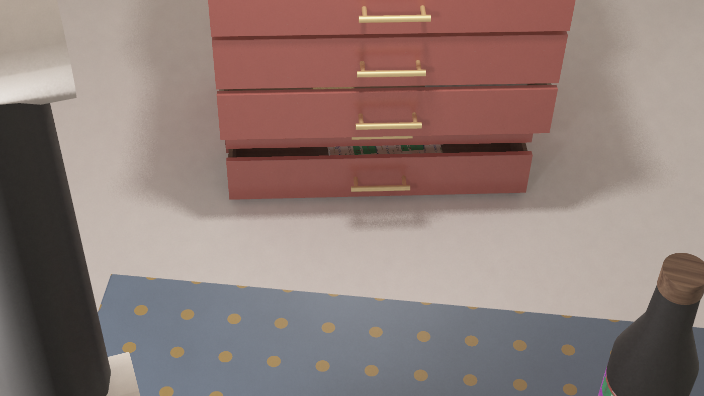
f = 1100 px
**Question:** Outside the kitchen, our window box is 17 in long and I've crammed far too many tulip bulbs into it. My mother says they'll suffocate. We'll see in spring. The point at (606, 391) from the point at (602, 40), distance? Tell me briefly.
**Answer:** It's about 73.9 in.

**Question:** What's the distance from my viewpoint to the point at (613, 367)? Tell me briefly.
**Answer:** Roughly 30.3 in.

